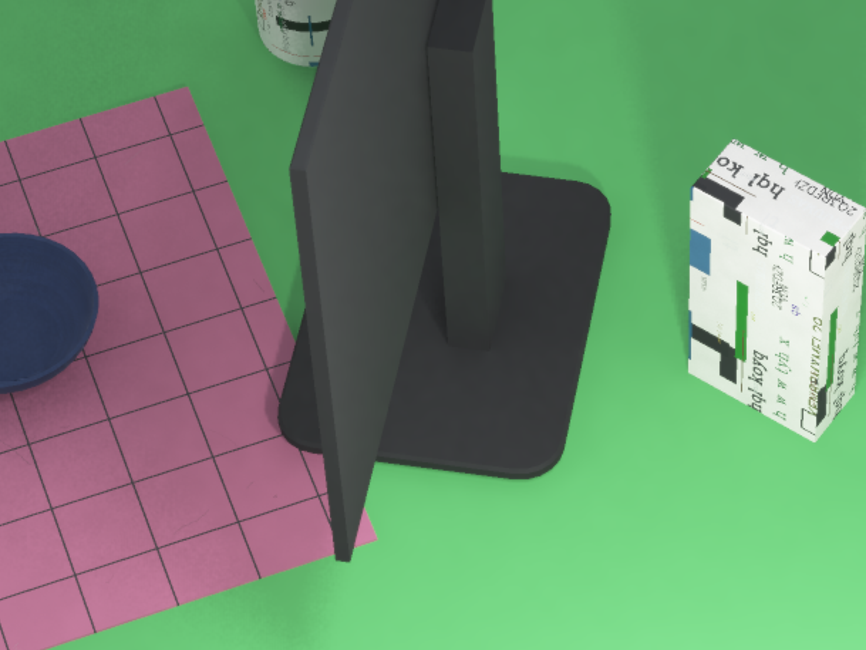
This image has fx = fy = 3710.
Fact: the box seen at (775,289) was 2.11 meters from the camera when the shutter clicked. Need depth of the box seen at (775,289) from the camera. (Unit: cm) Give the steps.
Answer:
Depth ~ 211.0 cm, as given
There's nothing to calculate: the depth is 211.0 cm.
